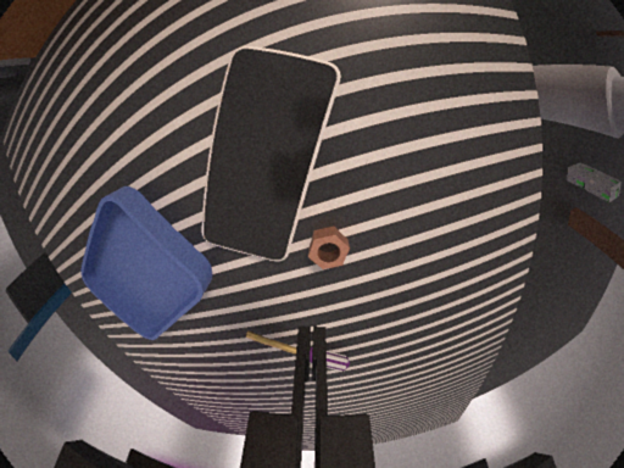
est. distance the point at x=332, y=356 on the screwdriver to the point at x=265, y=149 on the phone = 21.3 cm
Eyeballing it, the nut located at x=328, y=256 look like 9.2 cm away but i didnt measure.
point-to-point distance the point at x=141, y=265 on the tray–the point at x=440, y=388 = 48.4 cm
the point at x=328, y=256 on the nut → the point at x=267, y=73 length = 13.1 cm
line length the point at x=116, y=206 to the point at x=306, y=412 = 43.2 cm
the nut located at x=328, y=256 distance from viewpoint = 17.4 cm
